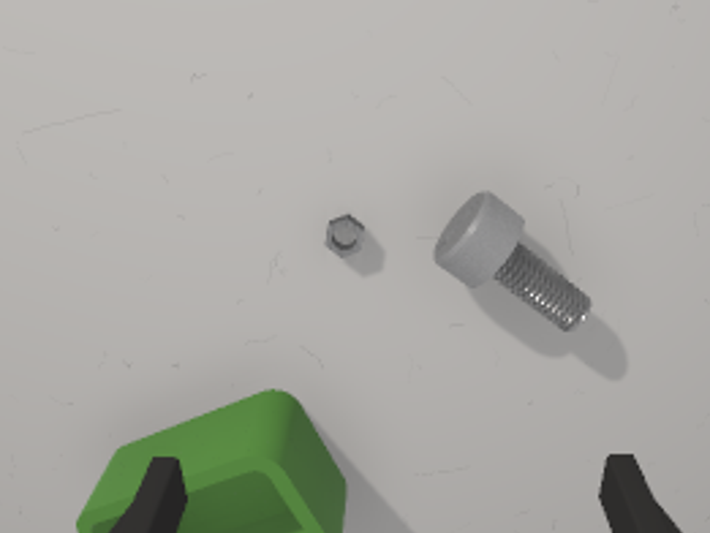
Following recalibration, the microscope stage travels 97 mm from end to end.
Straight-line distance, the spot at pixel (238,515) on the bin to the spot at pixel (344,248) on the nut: 170 mm.
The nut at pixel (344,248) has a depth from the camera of 311 mm.
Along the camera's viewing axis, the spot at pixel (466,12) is 278 mm out.
